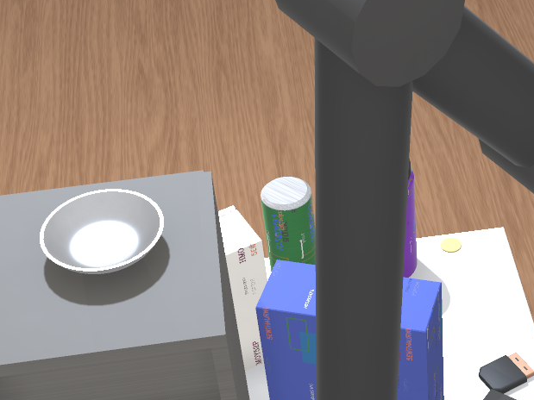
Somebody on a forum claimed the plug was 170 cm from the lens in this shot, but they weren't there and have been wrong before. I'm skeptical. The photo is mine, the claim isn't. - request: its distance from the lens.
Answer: The distance between the lens and the plug is 141.7 cm.
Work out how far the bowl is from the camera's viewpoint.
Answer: The distance between the lens and the bowl is 113.3 cm.
